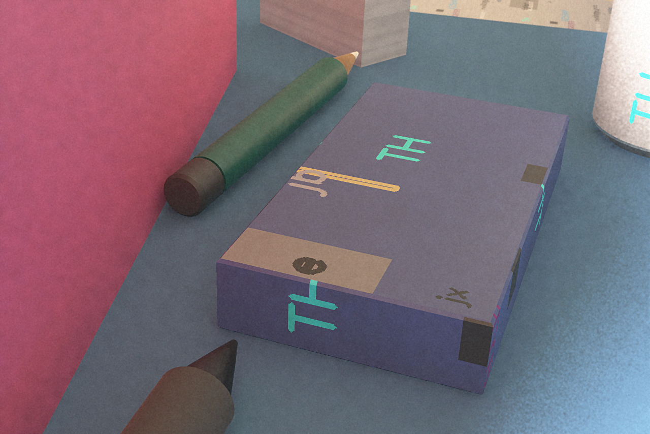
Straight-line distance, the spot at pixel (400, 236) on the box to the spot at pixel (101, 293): 76 mm.
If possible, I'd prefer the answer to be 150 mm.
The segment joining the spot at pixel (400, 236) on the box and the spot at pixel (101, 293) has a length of 76 mm.
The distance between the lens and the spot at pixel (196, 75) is 323 mm.
